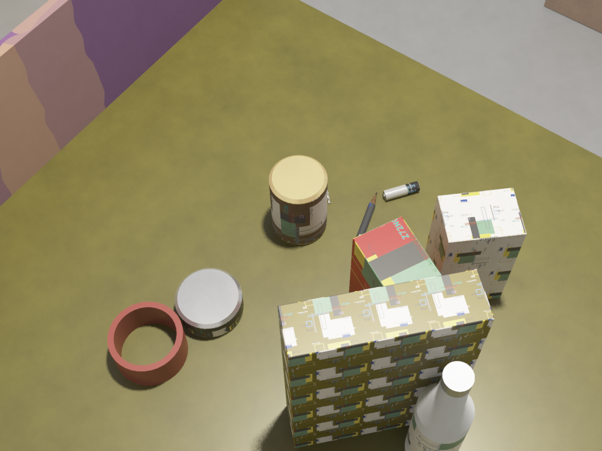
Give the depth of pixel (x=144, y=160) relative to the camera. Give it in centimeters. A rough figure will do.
121 cm

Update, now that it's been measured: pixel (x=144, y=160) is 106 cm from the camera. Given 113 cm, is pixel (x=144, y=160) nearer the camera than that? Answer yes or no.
Yes

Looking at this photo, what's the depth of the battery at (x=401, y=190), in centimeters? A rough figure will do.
102 cm

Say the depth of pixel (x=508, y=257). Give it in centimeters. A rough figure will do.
87 cm

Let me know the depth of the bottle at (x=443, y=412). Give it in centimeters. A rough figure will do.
73 cm

